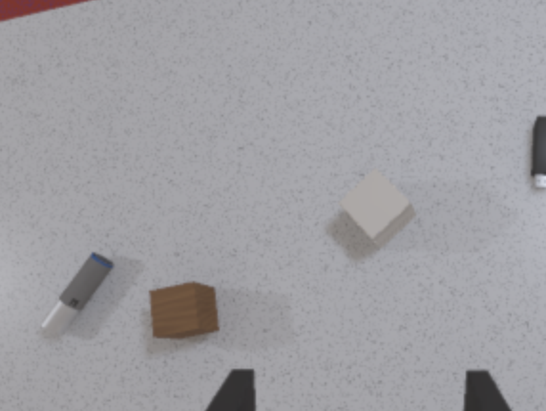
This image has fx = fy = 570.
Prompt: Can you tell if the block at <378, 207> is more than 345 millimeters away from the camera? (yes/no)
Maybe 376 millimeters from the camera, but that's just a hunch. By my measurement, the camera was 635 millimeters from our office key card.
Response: no

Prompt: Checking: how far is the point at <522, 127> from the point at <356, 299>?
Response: 137 millimeters

